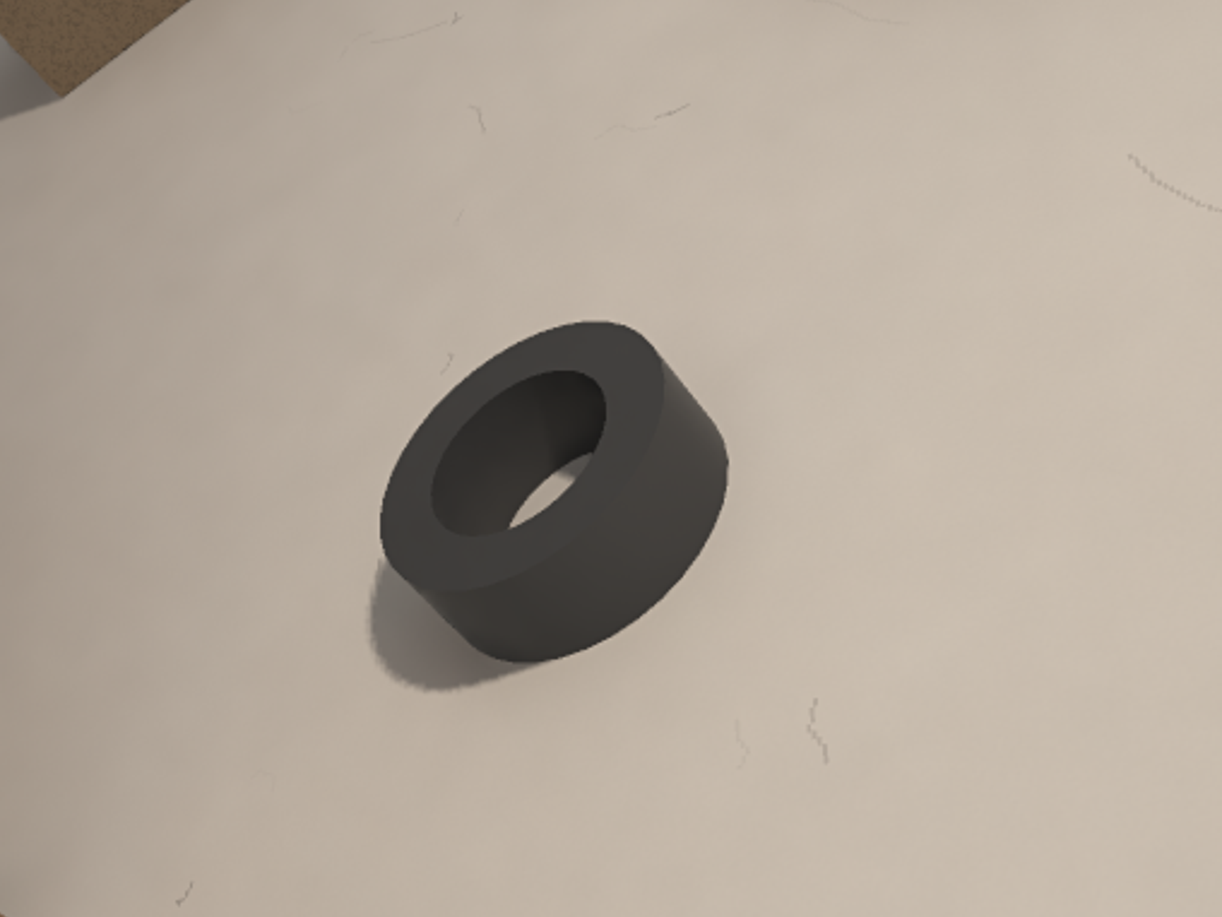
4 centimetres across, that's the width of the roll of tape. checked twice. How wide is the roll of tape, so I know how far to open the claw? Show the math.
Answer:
True size = 4.0 cm (from the question)
There's nothing to calculate: the width is 4.0 cm.
